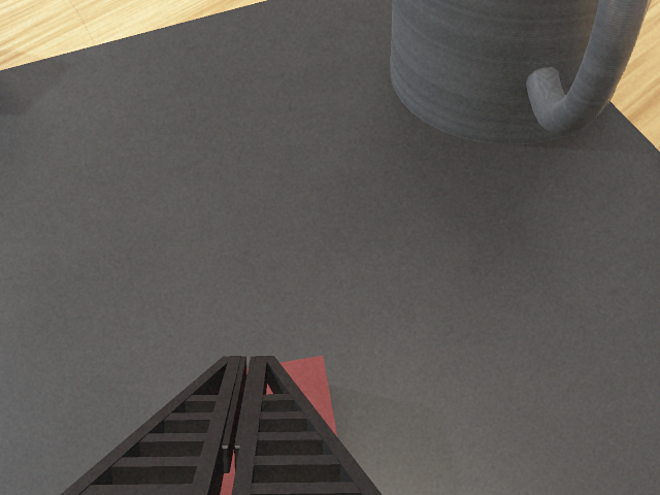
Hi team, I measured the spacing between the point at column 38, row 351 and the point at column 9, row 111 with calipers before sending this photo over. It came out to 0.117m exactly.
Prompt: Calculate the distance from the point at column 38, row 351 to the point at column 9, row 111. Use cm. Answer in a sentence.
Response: It comes to 11.7 cm.

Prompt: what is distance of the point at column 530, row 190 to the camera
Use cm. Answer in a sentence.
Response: It's 20.4 cm away.

